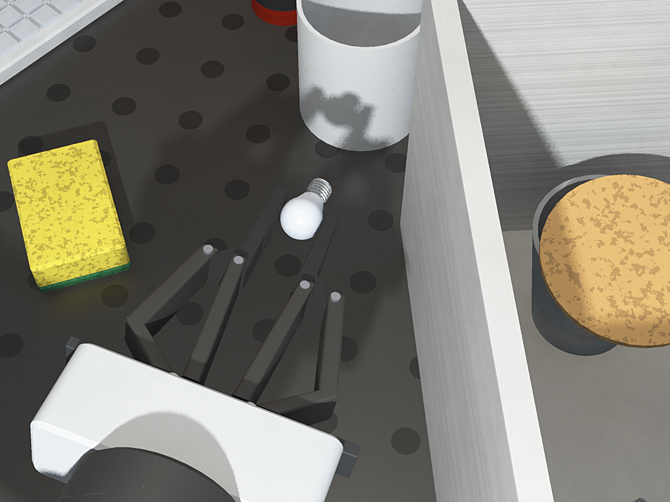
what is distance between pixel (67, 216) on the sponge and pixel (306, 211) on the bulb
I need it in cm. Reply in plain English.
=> As the crow flies, pixel (67, 216) on the sponge to pixel (306, 211) on the bulb is 22 cm.
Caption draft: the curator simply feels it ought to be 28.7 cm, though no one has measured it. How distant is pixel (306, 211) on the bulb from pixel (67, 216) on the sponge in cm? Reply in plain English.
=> Going straight from pixel (67, 216) on the sponge to pixel (306, 211) on the bulb covers 22 cm.
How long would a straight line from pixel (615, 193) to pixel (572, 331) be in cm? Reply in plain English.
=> Measured in 3D, the distance from pixel (615, 193) to pixel (572, 331) is 8.5 cm.
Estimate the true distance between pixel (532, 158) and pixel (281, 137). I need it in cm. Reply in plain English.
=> The segment joining pixel (532, 158) and pixel (281, 137) has a length of 19.1 cm.
